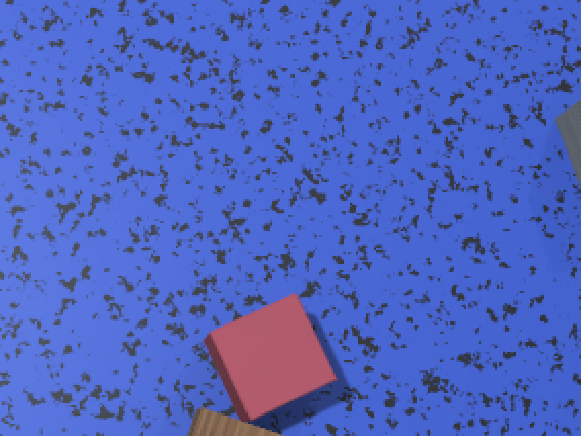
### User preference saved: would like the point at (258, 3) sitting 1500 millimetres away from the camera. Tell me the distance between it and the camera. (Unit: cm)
44.3 cm.

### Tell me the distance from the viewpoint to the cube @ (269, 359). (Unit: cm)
37 cm.

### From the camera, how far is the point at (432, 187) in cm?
43.7 cm.

